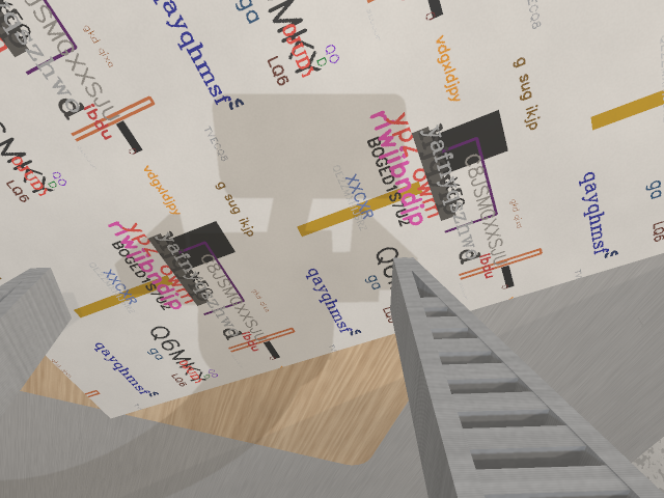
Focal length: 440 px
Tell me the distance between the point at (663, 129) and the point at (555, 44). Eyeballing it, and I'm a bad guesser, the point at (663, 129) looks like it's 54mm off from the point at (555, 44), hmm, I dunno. approx. 55mm
